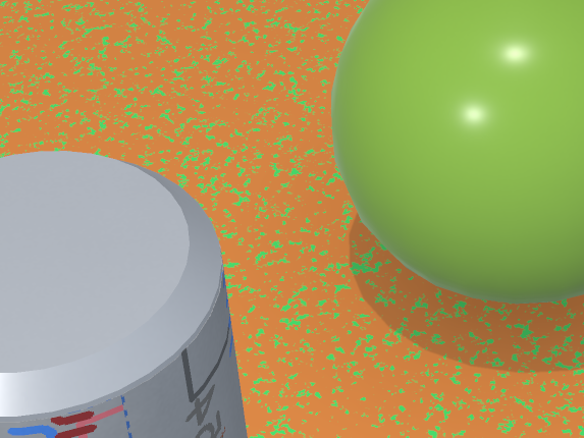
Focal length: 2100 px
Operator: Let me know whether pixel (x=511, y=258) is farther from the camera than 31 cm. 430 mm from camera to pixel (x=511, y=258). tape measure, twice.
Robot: yes
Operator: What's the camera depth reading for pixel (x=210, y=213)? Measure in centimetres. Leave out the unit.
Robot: 50.1
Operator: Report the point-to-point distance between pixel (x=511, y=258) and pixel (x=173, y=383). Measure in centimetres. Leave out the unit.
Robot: 15.9
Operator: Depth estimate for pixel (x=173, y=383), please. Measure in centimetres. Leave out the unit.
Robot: 28.4
